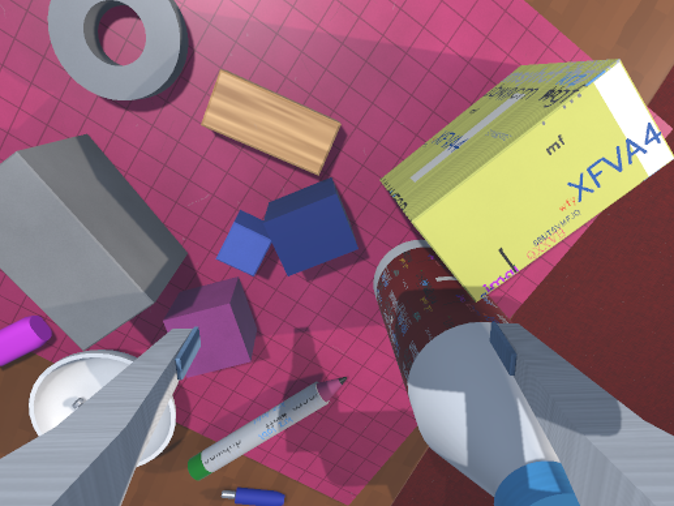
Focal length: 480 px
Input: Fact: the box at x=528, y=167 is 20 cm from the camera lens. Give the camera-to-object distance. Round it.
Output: 20 cm
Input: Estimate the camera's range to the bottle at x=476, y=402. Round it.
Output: approx. 17 cm
